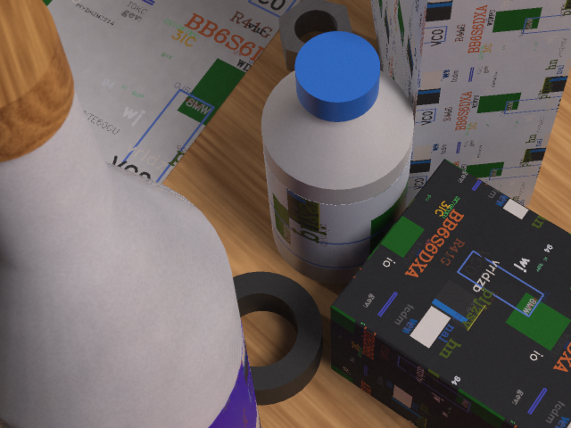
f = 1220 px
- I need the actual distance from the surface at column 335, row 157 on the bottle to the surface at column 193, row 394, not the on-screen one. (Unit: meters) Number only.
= 0.15
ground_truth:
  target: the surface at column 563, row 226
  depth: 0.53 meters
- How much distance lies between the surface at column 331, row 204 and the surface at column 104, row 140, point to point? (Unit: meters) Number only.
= 0.146
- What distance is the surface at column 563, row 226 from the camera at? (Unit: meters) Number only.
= 0.53
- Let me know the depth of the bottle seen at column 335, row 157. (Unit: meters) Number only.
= 0.439
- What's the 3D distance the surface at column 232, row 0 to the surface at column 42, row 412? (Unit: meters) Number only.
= 0.331
